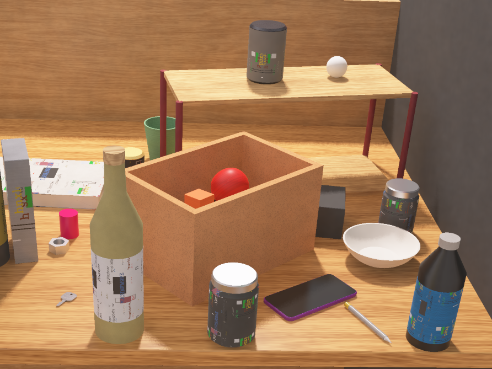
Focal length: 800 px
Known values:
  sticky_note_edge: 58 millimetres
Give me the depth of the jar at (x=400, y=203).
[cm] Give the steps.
Actual size: about 6.6 cm
Edge pixels: (382, 201), (417, 207)
Apparent size = sqrt((417 - 382)^2 + (207 - 201)^2) = 36 px
Depth = focal length * actual size / apparent size = 800 * 6.6 / 36 = 146.7 cm
